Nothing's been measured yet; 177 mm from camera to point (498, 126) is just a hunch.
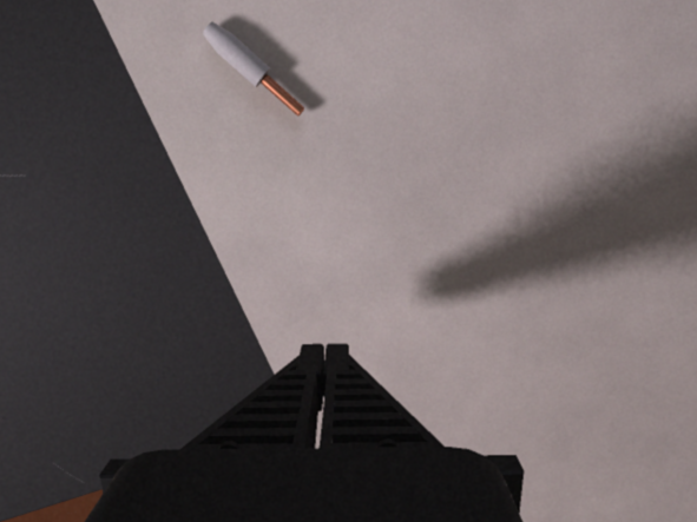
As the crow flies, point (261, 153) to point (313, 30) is 48 mm.
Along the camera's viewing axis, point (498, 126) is 178 mm out.
